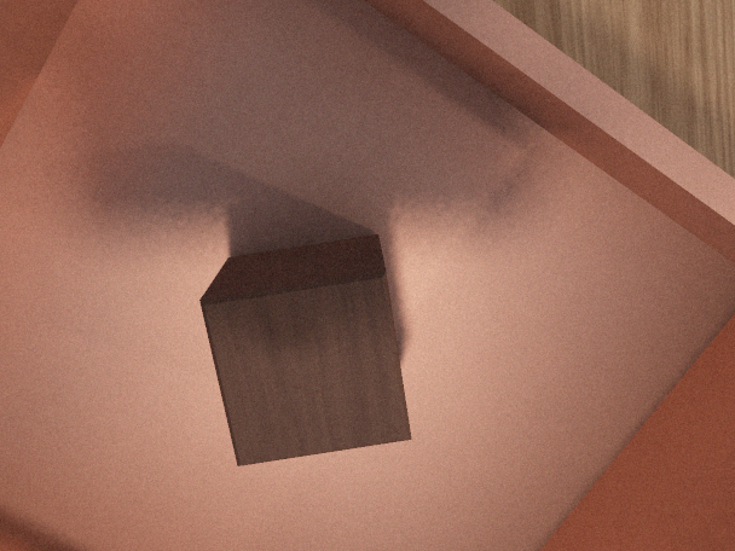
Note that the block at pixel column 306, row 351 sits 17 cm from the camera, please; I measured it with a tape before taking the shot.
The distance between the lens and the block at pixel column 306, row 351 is 17 cm.
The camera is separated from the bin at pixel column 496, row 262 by 21.1 cm.
